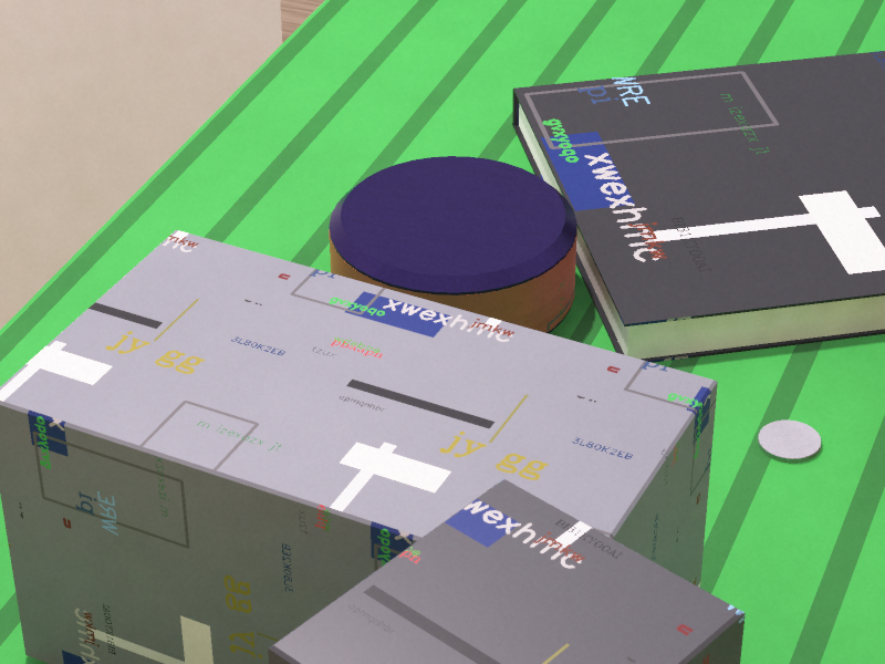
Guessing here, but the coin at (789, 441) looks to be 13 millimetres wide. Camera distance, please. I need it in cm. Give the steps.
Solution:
Real size ≈ 2.0 cm
Opposite edges: (758, 441), (821, 441)
Apparent size = 821 − 758 = 63 px
Focal length ≈ 2160 px
Distance = focal length × real size / apparent size = 2160 × 2.0 / 63 = 68.6 cm
